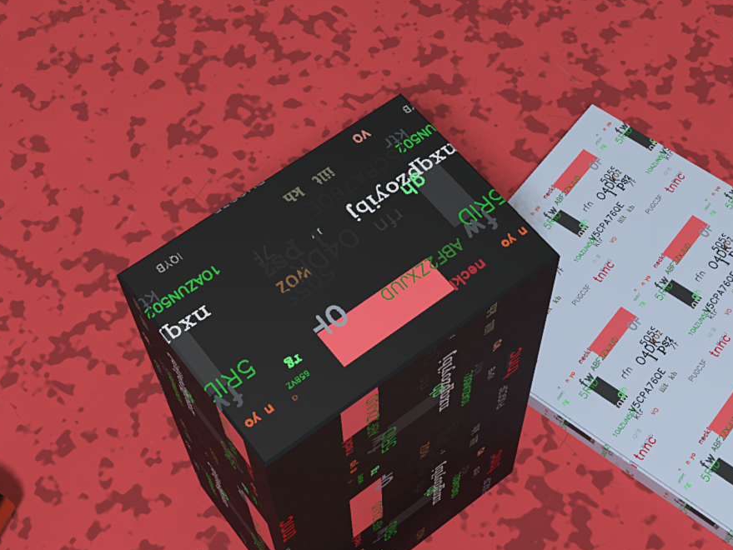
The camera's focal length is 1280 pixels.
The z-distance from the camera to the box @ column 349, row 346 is 31 cm.
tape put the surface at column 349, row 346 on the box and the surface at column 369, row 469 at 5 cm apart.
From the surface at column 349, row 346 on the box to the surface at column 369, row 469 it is 5 cm.
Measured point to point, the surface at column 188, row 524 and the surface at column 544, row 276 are 18 cm apart.
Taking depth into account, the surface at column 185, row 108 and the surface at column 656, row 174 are 19 cm apart.
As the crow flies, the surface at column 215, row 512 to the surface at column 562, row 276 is 15 cm.
